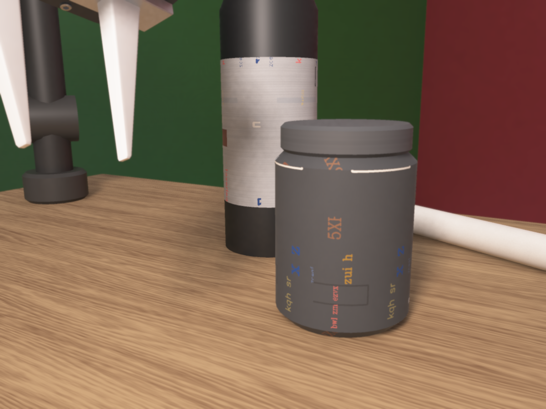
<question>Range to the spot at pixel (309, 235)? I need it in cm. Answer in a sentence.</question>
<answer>It's roughly 25cm from the lens.</answer>
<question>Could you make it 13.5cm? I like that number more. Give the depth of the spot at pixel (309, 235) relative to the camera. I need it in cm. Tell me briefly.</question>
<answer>About 25cm.</answer>
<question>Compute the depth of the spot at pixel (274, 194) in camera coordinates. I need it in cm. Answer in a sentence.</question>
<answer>I'd estimate 37.8cm.</answer>
